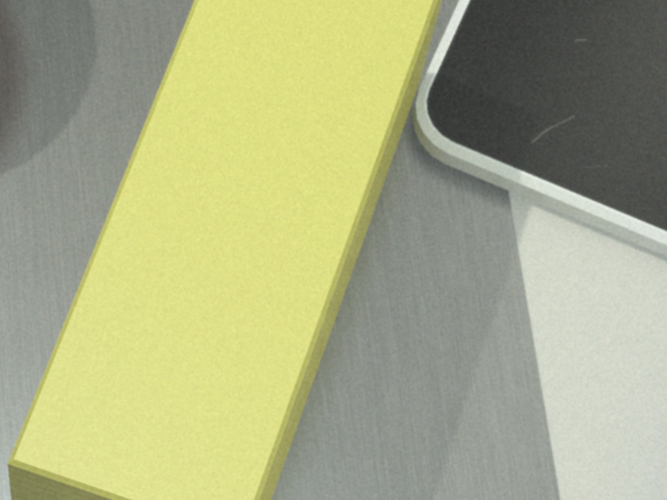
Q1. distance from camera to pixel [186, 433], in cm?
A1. 41.8 centimetres

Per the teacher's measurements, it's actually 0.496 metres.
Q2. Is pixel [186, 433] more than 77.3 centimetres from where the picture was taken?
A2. no

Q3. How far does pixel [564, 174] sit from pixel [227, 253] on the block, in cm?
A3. 11.2 centimetres

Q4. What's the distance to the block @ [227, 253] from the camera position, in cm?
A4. 51.1 centimetres

